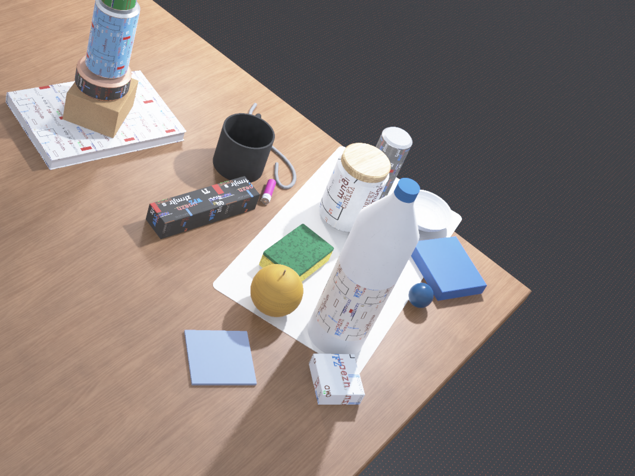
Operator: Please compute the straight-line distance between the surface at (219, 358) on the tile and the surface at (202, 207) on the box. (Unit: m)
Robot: 0.26
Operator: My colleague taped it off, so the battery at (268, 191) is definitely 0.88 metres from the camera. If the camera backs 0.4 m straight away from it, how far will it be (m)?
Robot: 1.28
